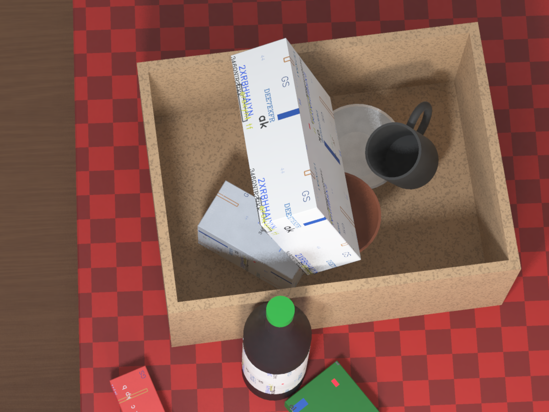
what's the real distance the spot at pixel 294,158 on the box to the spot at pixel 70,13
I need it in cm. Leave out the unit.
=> 126
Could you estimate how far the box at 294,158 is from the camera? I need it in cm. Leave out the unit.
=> 226
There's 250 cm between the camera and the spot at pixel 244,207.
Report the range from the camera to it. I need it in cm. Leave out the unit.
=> 250
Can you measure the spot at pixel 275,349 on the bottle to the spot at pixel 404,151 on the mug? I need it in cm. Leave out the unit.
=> 37
